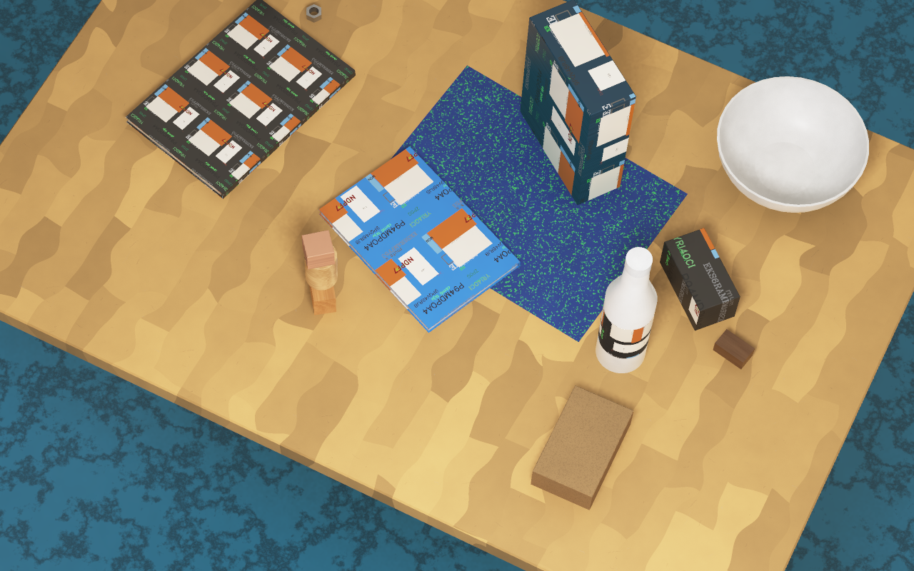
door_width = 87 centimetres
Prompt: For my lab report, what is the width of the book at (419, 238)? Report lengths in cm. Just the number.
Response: 15

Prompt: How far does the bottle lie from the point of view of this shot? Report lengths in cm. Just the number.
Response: 267

